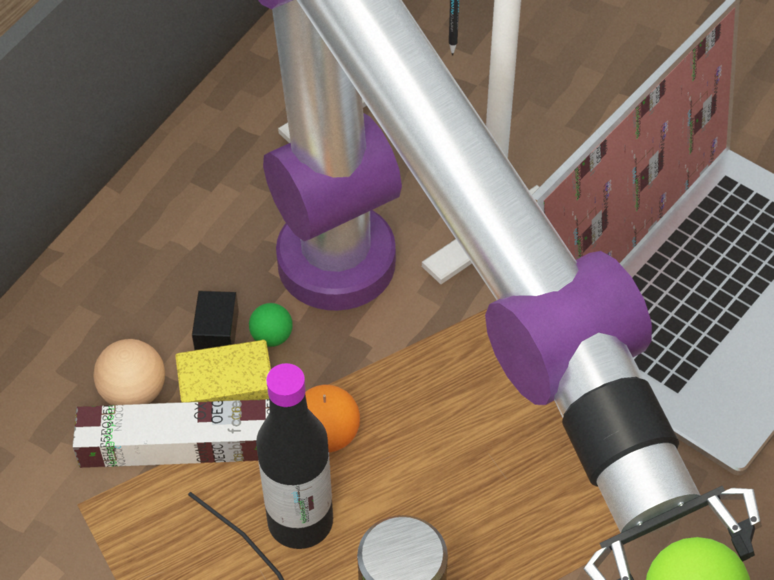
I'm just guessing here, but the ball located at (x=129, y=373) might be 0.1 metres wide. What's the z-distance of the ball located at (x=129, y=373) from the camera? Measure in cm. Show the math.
True size ≈ 6.5 cm
Opposite edges: (93, 373), (164, 370)
Apparent size = √((164 − 93)² + (373 − 370)²) = 71 px
Focal length ≈ 1540 px
Distance = focal length × true size / apparent size = 1540 × 6.5 / 71 = 141.0 cm
